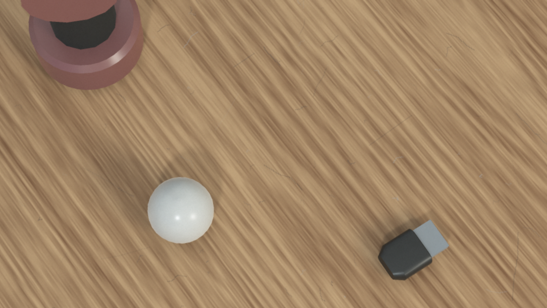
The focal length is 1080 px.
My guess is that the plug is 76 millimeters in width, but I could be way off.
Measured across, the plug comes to 26 millimeters.
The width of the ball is 42 millimeters.
